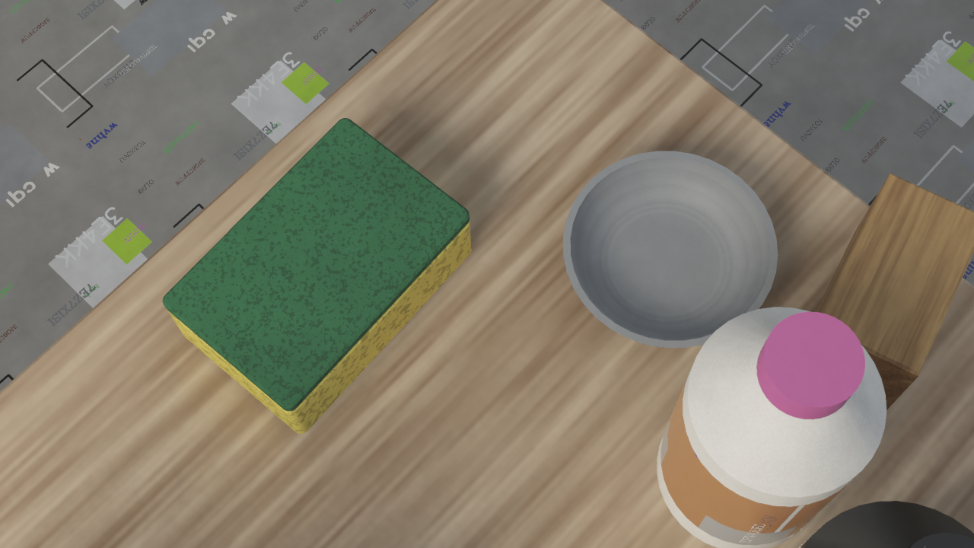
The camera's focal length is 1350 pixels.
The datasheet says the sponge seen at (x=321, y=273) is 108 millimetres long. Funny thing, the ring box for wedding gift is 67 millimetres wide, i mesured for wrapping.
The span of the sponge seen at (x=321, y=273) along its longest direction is 108 millimetres.
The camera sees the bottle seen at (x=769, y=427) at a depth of 417 millimetres.
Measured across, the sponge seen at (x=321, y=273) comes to 76 millimetres.
